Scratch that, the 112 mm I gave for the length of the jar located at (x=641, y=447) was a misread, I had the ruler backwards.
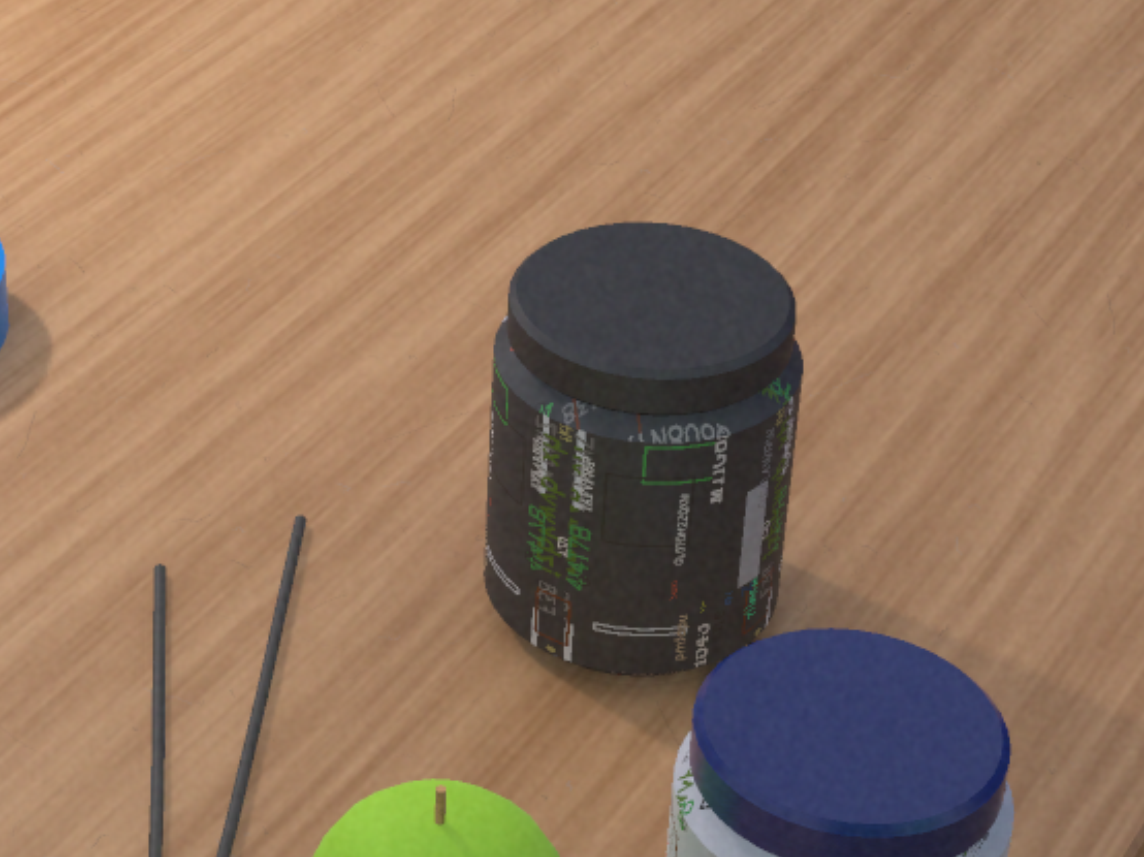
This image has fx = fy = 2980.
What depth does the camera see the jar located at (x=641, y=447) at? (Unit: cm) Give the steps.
Actual size ≈ 12.6 cm
Endpoints: (634, 675), (653, 223)
Size in the image = √((653 - 634)² + (675 - 223)²) = 452 px
Distance from the camera = focal length · actual size / size in the image = 2980 · 12.6 / 452 = 83.1 cm
